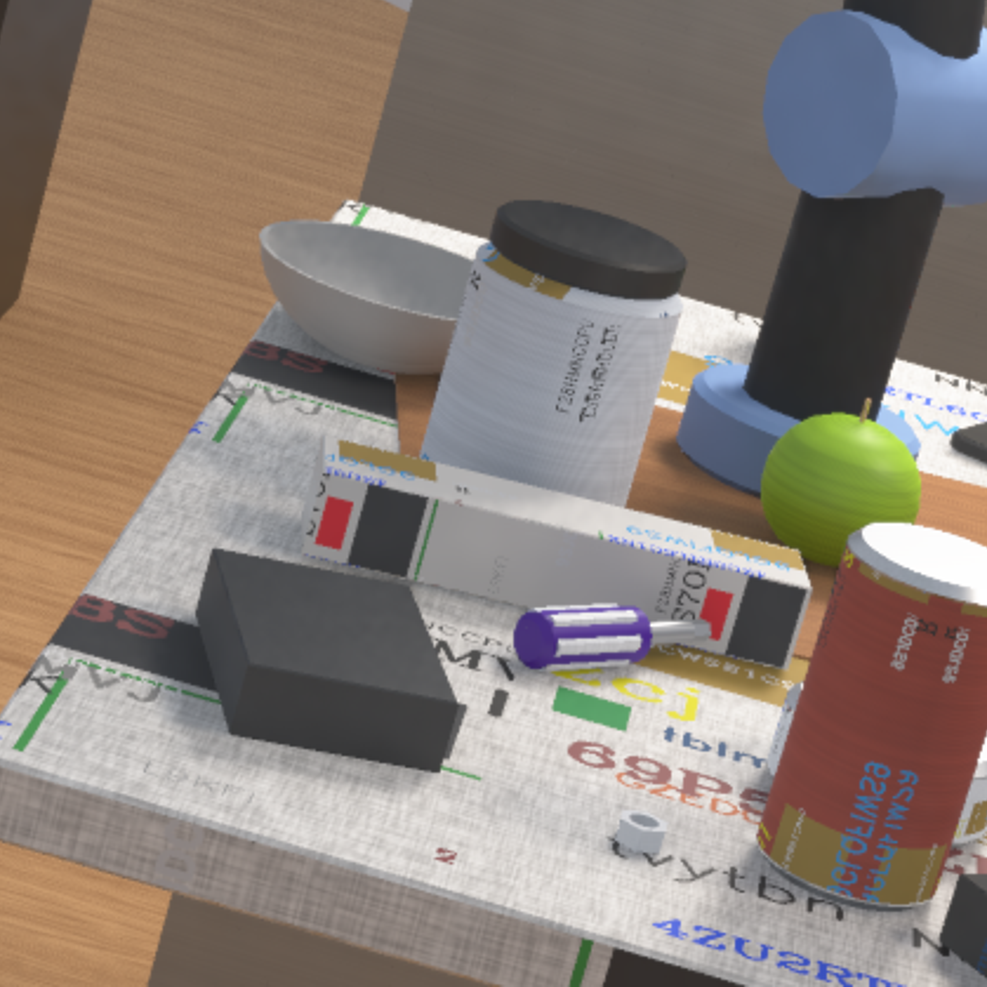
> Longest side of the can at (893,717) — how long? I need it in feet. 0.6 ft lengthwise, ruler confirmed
0.6 ft
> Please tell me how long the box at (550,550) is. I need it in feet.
0.9 ft
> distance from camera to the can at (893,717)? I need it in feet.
6.7 ft
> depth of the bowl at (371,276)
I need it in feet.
9.3 ft
